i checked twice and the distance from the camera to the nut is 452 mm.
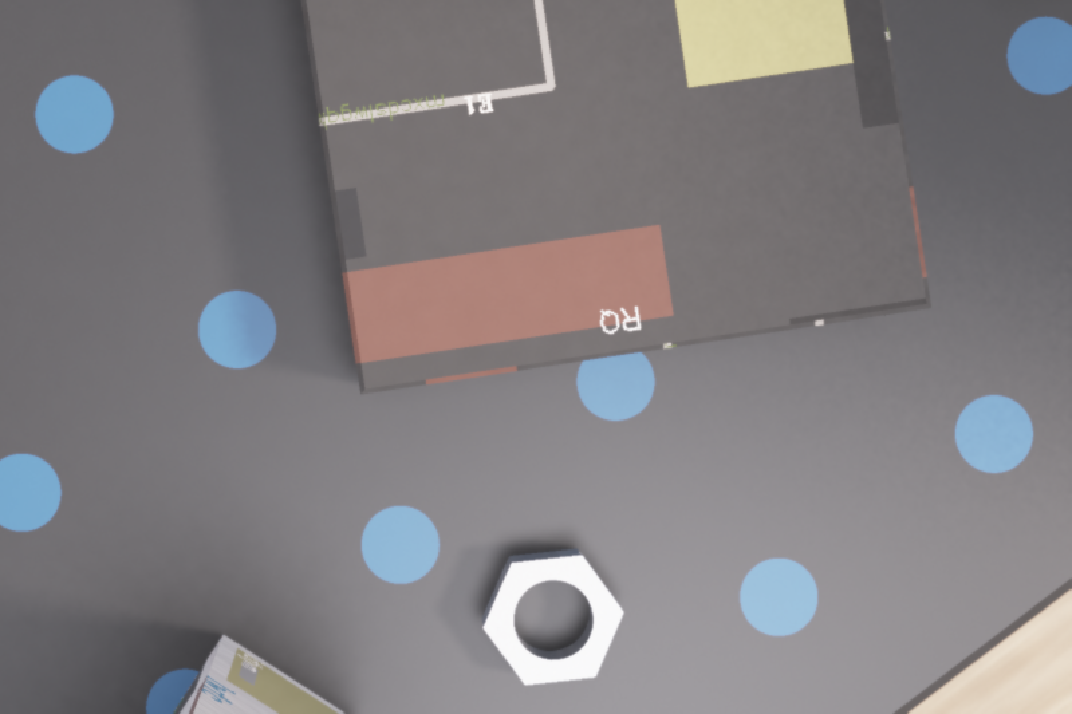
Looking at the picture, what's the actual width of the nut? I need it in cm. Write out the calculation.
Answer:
Distance from the camera ~ 45.2 cm (your figure)
Endpoints: (503, 652), (600, 580)
Size in pixels = sqrt((600 - 503)**2 + (652 - 580)**2) = 121 px
Focal length ~ 2860 px
Physical size = distance from the camera * size in pixels / focal length = 45.2 * 121 / 2860 = 1.9 cm
